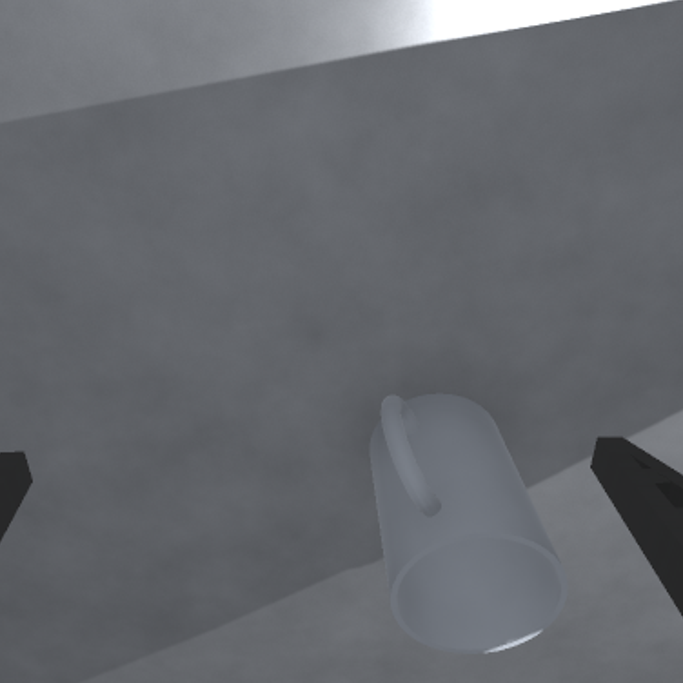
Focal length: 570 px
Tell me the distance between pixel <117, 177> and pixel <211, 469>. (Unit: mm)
193
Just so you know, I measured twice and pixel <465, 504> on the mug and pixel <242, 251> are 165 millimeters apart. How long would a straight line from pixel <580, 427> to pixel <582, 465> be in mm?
30
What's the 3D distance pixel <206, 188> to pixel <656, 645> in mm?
469
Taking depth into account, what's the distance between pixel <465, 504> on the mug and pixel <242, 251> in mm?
165
